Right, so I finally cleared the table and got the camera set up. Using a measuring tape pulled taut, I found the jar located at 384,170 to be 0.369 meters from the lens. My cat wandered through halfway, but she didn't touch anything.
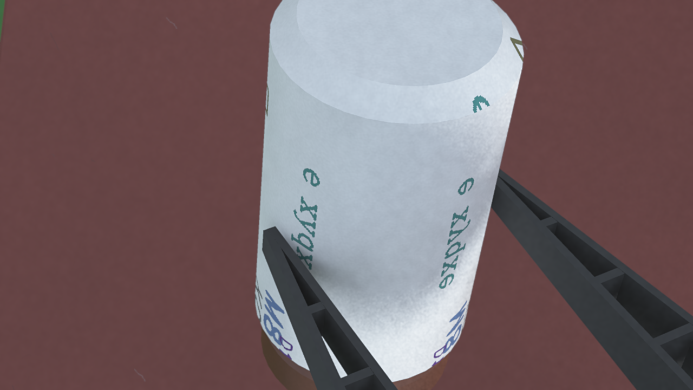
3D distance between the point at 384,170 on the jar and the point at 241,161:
0.413 meters.
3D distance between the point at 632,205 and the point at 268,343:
0.368 meters.
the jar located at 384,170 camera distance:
0.369 meters.
